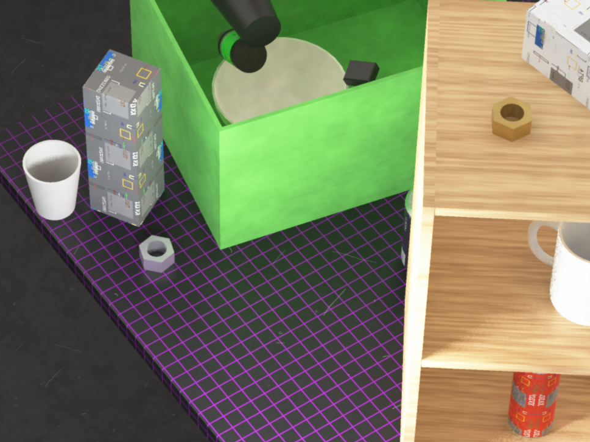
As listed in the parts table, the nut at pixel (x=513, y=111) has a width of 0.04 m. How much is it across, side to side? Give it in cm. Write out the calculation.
Actual span ≈ 4.0 cm (your figure)
There's nothing to calculate: the width is 4.0 cm.
